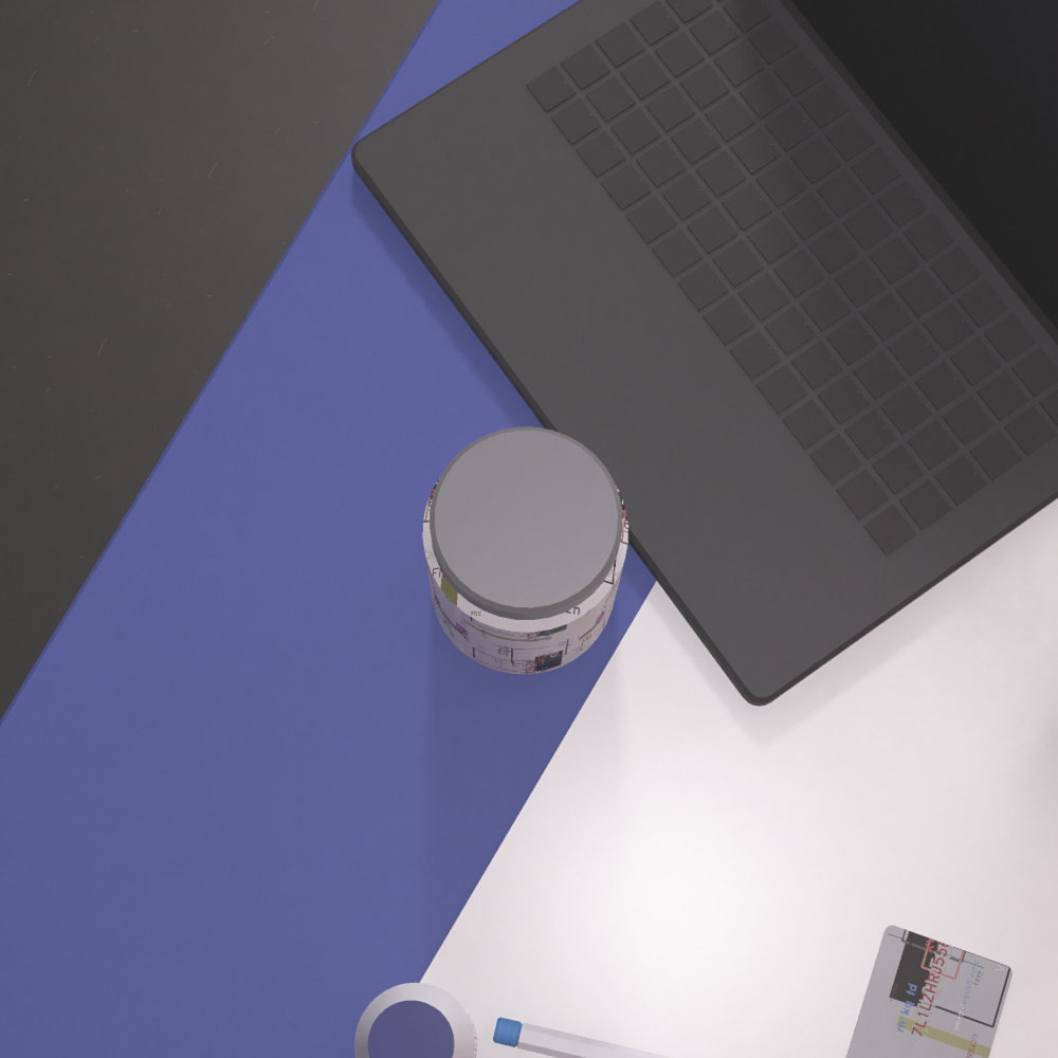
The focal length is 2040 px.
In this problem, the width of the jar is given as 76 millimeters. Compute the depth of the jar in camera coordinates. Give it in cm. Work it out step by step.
Real span = 7.6 cm (given)
Edge pixels: (428, 565), (627, 534)
Span in pixels = √((627 - 428)² + (565 - 534)²) = 201 px
Depth = focal length × real span / span in pixels = 2040 × 7.6 / 201 = 77.1 cm
